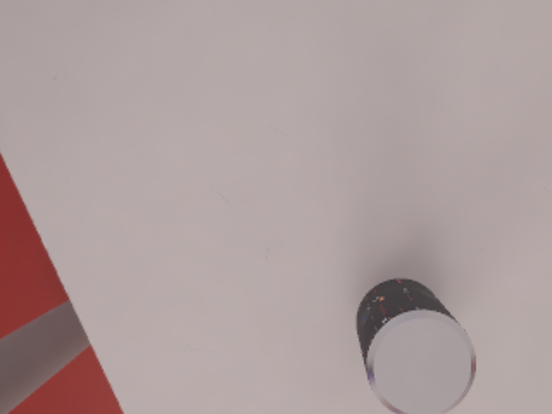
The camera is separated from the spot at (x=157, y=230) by 55.2 cm.
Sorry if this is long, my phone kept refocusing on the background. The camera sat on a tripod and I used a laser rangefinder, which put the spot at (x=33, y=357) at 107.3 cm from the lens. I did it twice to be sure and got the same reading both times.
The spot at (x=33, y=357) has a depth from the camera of 107.3 cm.
